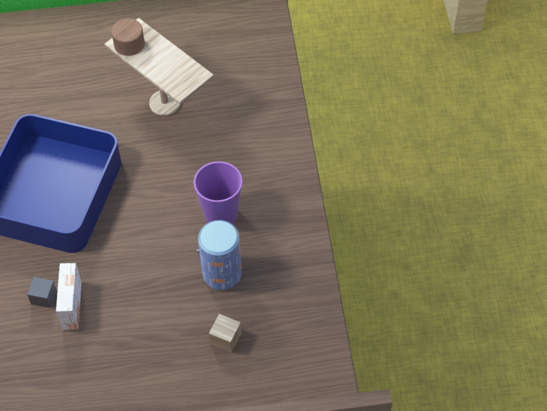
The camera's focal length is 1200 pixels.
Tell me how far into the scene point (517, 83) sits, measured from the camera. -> ~3.23 m
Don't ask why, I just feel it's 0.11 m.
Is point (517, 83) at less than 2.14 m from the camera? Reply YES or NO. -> NO
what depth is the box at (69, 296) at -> ~1.92 m
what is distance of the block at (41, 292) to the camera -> ~1.96 m
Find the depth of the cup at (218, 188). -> ~2.06 m
